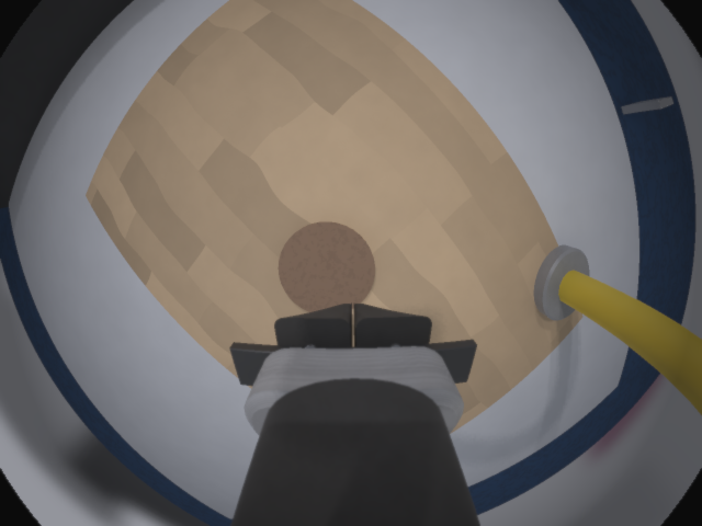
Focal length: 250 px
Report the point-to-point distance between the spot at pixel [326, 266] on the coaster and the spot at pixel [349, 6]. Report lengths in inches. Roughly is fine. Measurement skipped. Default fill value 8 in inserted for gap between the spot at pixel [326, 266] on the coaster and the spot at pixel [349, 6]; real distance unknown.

11 in.

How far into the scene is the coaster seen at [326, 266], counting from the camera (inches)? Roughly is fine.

9 in.

